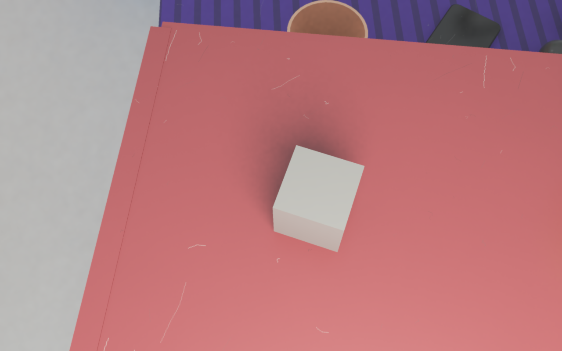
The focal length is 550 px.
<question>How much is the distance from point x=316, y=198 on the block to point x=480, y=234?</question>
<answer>6.8 cm</answer>
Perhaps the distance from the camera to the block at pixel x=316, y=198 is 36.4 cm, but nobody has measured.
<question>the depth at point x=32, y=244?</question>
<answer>148.2 cm</answer>
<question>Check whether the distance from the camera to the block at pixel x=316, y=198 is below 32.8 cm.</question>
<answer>yes</answer>
